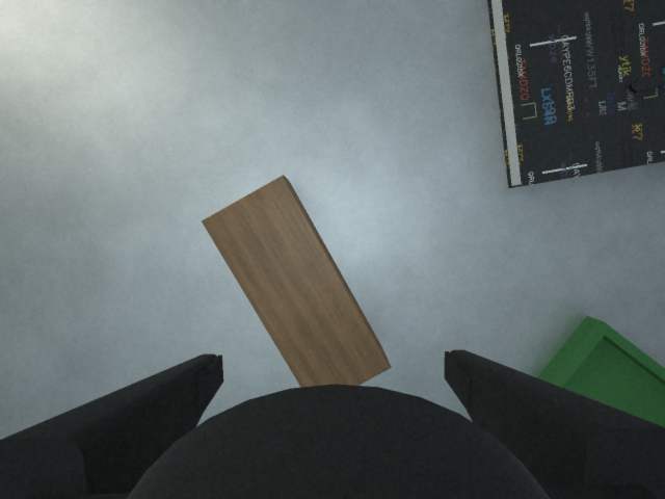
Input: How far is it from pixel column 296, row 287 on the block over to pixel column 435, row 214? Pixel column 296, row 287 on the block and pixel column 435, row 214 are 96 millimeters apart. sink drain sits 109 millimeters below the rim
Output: 96 millimeters.
